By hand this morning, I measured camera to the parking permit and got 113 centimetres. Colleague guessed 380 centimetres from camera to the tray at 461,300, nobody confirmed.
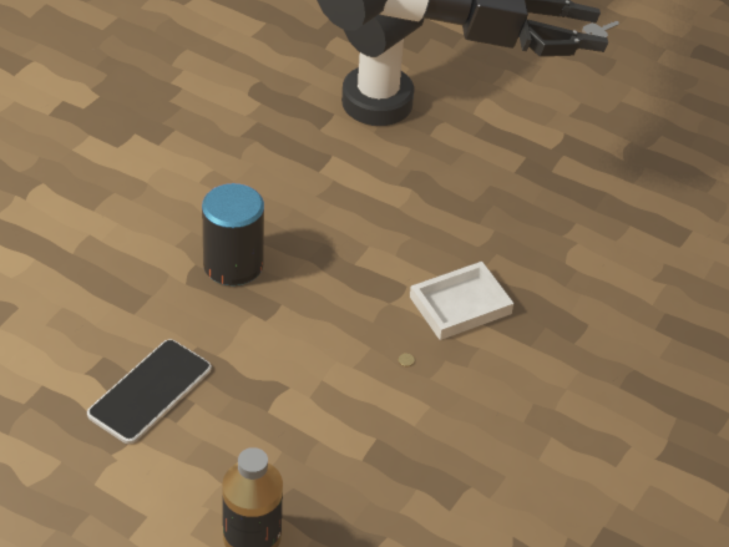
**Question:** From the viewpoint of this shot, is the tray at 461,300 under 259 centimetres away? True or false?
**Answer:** true

